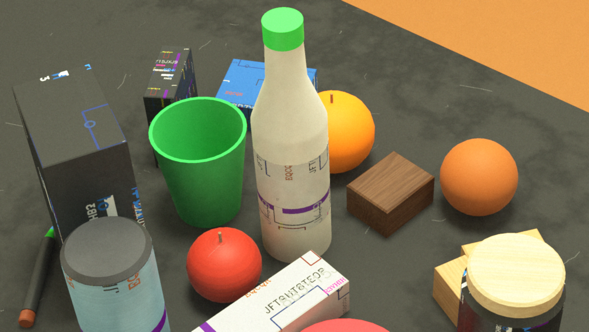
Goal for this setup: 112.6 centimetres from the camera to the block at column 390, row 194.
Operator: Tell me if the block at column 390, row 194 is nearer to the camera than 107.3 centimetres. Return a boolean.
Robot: true
